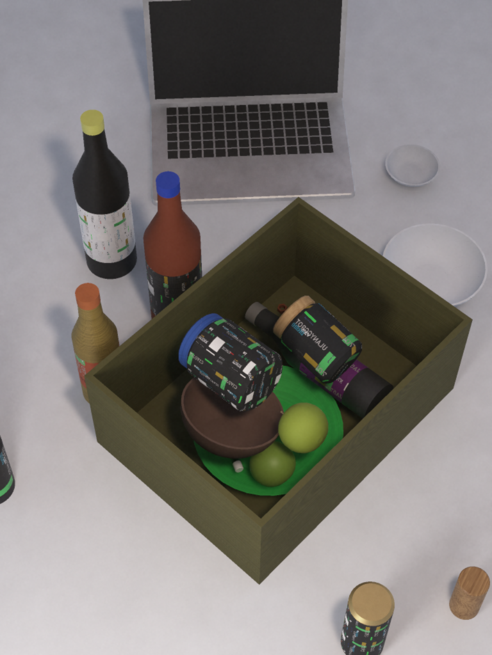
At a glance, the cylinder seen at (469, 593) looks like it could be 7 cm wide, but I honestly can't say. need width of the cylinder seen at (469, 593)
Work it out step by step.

Distance from the camera ≈ 146.6 cm
Endpoints: (454, 587), (483, 598)
Size in the image = √((483 − 454)² + (598 − 587)²) = 31 px
Focal length ≈ 1220 px
Actual size = distance from the camera × size in the image / focal length = 146.6 × 31 / 1220 = 3.7 cm
